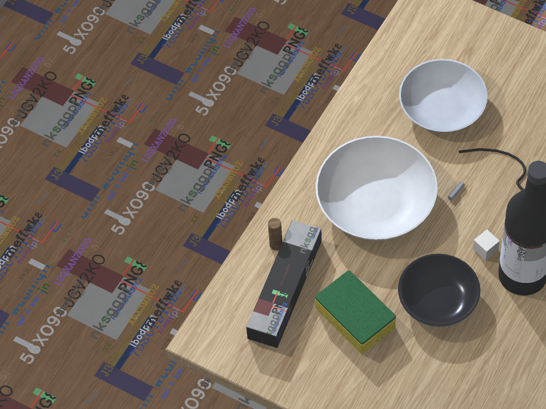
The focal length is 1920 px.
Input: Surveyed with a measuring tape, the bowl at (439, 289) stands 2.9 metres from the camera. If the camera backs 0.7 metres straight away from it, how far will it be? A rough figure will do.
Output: 3.6 metres
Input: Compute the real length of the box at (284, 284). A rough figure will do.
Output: Approximately 0.2 metres
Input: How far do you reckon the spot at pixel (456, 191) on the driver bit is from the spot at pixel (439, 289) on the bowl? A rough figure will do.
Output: Approximately 0.2 metres
